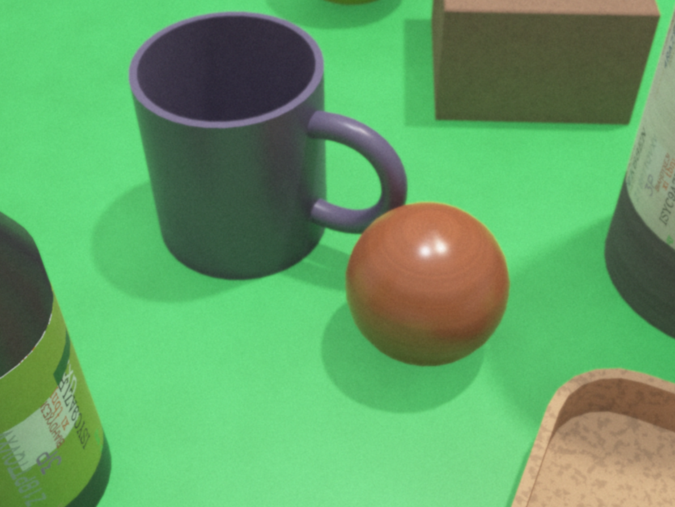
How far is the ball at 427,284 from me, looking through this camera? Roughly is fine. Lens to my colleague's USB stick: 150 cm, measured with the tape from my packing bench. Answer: 29 cm.
